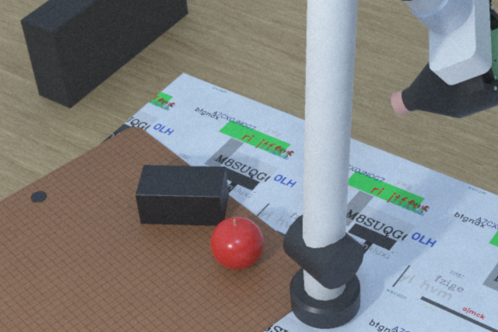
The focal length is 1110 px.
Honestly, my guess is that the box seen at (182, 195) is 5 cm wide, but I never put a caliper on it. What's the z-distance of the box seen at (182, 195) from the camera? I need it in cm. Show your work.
Real size ~ 7.8 cm
Edge pixels: (181, 224), (182, 165)
Size in the image = sqrt((182 - 181)**2 + (224 - 165)**2) = 59 px
Distance = focal length * real size / size in the image = 1110 * 7.8 / 59 = 146.7 cm
